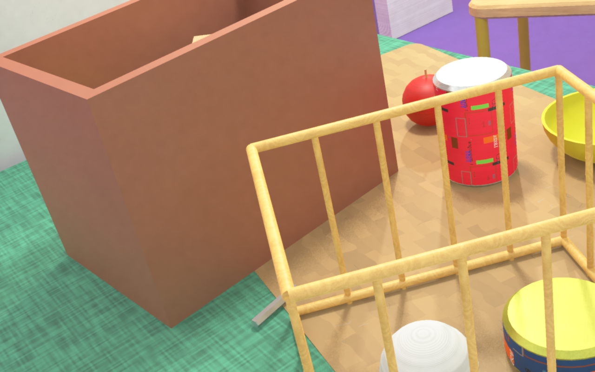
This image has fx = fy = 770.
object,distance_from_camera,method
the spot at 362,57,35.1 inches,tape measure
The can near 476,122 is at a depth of 34.3 inches.
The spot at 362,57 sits 35.1 inches from the camera.
